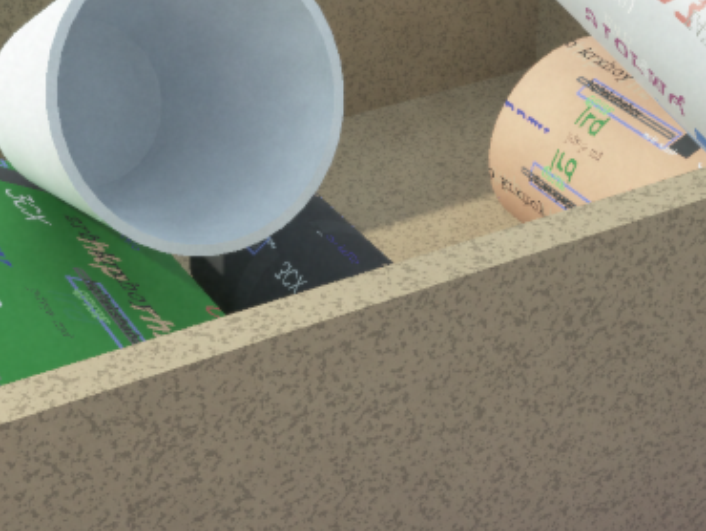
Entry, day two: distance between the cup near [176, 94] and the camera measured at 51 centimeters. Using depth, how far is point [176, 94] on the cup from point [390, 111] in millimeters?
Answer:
206 millimeters
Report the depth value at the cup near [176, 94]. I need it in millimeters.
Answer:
510 millimeters
